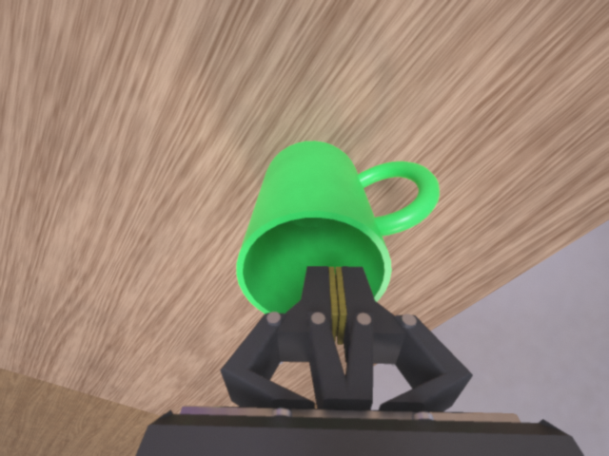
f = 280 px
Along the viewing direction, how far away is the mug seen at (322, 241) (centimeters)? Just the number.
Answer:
21
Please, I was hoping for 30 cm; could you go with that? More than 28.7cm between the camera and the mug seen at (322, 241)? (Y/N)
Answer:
N
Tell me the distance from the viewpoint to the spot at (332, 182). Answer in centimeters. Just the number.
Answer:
13.7
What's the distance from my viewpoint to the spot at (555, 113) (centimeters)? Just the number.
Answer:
18.2
